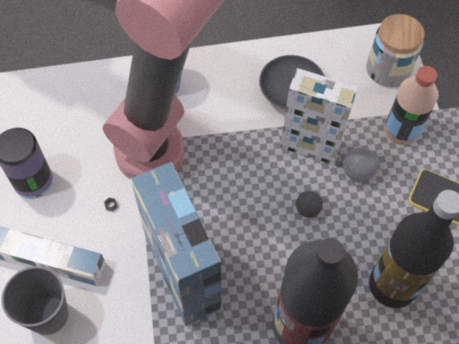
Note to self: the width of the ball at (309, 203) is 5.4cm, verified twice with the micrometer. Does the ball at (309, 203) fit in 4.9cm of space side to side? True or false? False.
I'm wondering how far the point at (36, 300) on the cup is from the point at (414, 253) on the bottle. 74.6cm.
